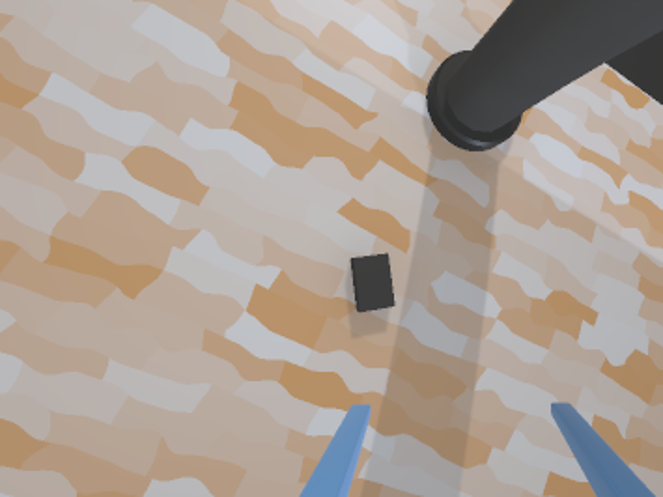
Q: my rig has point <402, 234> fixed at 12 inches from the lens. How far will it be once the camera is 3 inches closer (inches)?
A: 9 inches
